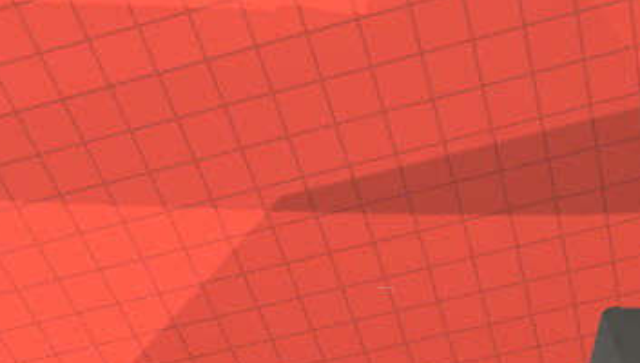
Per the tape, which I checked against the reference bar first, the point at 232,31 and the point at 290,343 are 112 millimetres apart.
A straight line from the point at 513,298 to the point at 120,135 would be 136 millimetres long.
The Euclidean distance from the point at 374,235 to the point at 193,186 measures 58 millimetres.
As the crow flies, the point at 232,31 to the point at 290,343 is 112 millimetres.
